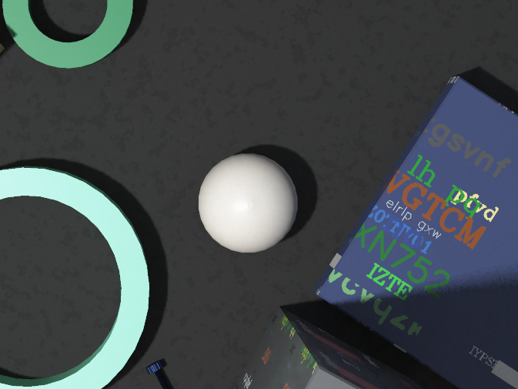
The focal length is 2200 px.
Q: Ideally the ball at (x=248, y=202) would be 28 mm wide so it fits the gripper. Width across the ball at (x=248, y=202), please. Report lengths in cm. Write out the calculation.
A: Depth ~ 87.1 cm
Edges: (198, 202), (297, 202)
Span in the image = 297 - 198 = 99 px
Physical span = depth * span in the image / focal length = 87.1 * 99 / 2200 = 3.9 cm
